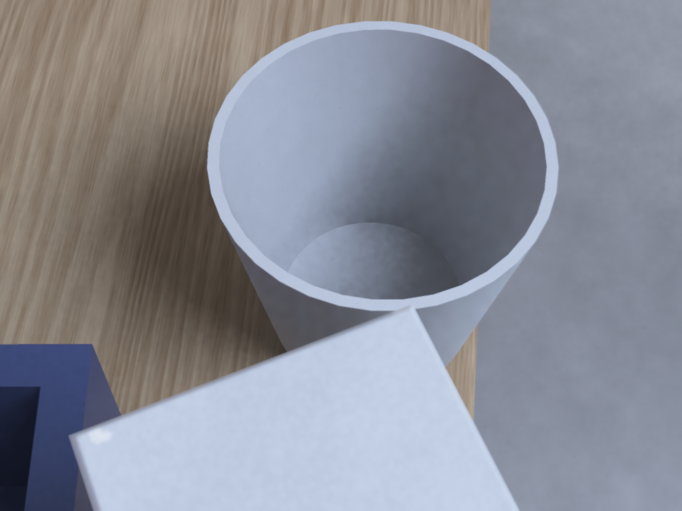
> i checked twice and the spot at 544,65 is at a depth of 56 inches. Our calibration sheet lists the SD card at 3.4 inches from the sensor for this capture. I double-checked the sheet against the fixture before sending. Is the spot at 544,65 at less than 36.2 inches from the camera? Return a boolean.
false
